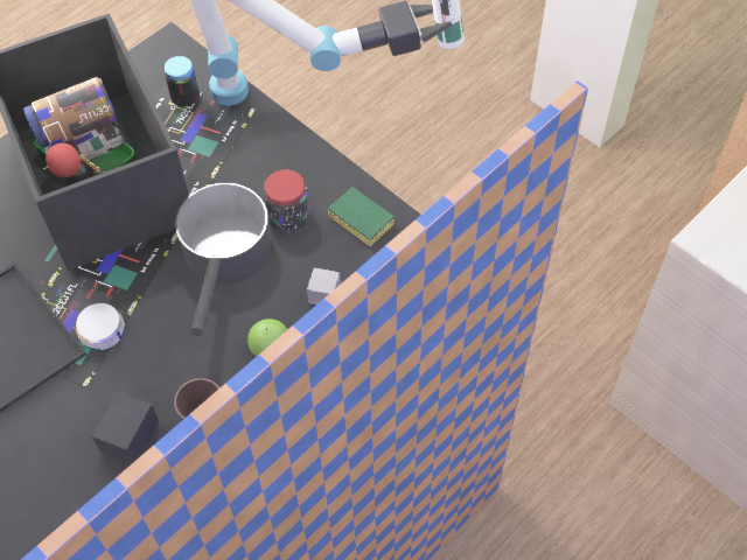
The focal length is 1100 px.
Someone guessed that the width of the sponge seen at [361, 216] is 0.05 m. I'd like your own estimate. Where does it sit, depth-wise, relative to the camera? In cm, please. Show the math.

Actual size ≈ 7.5 cm
Edge pixels: (349, 231), (371, 201)
Size in pixels = √((371 − 349)² + (231 − 201)²) = 37 px
Distance from the camera = focal length × actual size / size in pixels = 1100 × 7.5 / 37 = 223.0 cm
